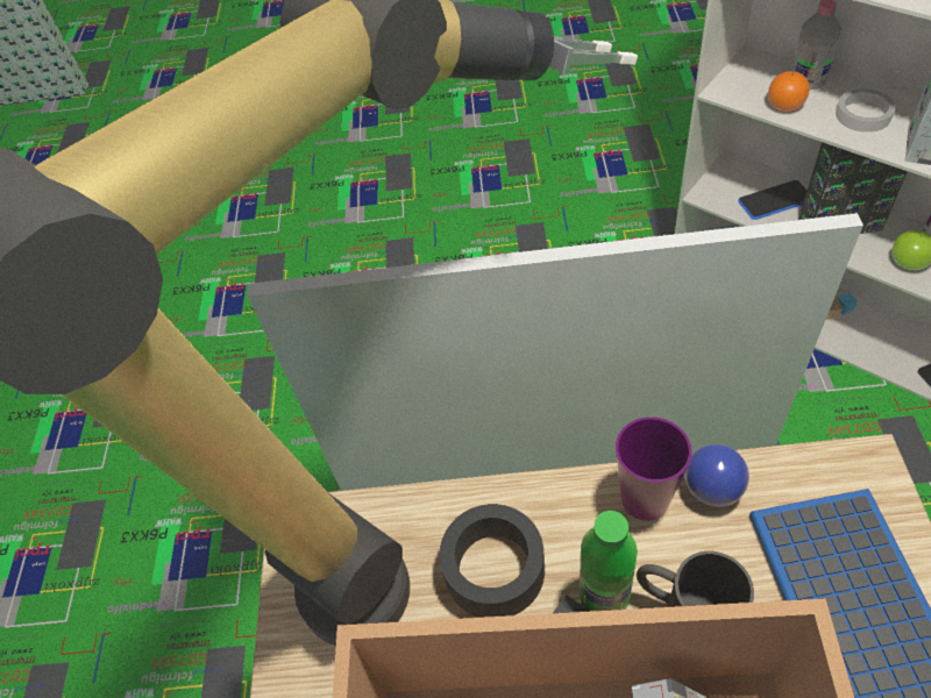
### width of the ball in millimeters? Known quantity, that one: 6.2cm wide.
The span of the ball from edge to edge is 62 mm.

